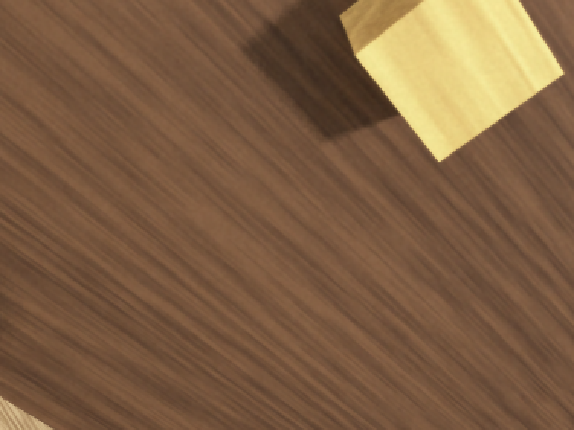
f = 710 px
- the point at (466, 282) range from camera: 27.3 centimetres
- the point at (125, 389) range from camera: 29.4 centimetres
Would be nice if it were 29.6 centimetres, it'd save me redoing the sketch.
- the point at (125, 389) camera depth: 29.4 centimetres
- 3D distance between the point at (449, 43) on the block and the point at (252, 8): 6.5 centimetres
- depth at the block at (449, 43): 18.5 centimetres
